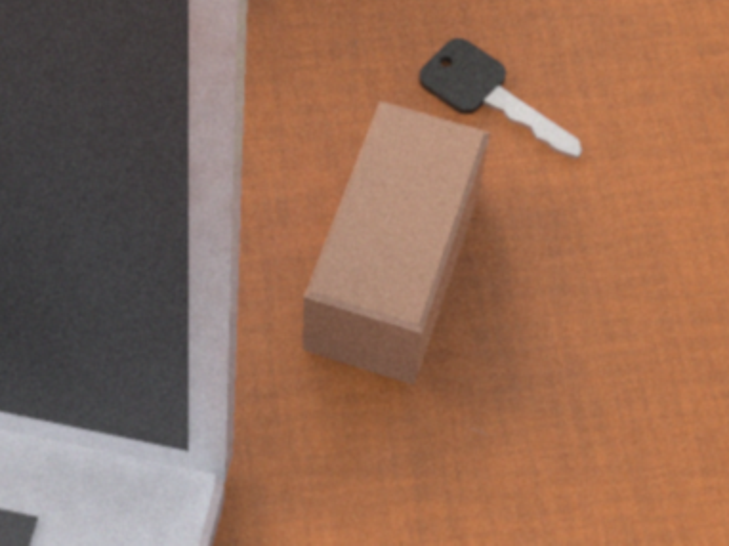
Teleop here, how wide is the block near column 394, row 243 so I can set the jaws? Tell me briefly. Approximately 0.032 metres.
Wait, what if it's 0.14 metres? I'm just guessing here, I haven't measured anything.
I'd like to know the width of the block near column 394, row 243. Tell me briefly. 0.032 metres or so.
